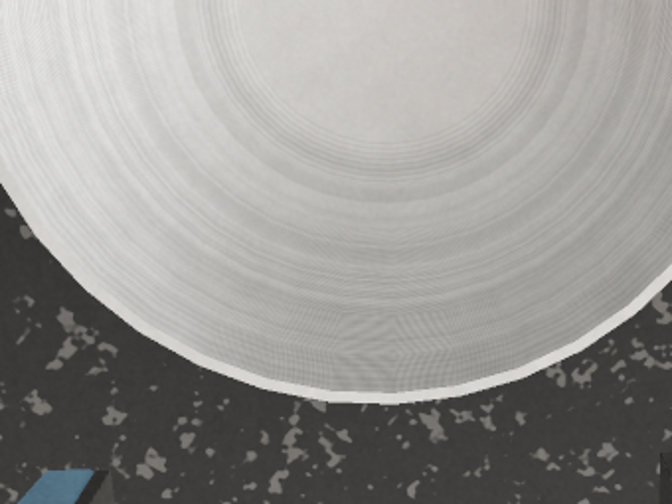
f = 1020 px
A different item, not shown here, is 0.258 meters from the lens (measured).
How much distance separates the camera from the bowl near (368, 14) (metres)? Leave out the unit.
0.28

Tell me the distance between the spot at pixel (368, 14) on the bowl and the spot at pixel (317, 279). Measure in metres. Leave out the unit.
0.074

